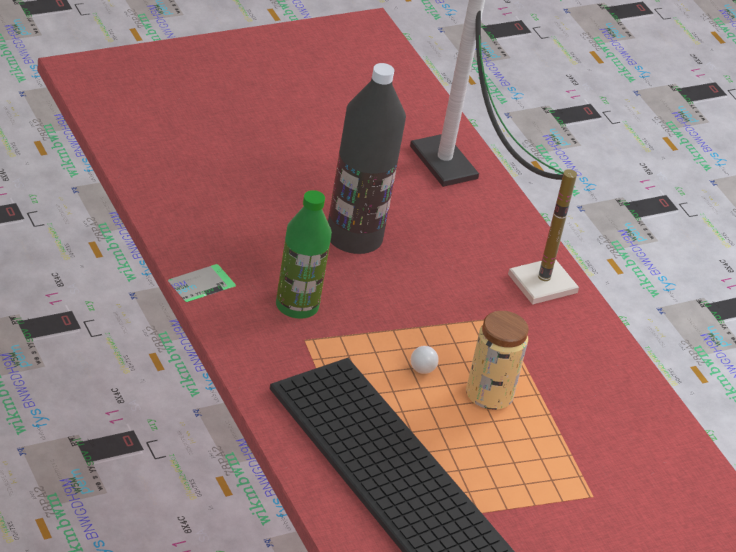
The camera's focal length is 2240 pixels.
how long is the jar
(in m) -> ~0.14m
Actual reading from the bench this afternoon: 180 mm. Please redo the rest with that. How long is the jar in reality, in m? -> 0.18m
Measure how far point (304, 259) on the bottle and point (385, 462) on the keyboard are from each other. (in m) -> ~0.42m
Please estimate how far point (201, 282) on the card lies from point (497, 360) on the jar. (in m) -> ~0.59m
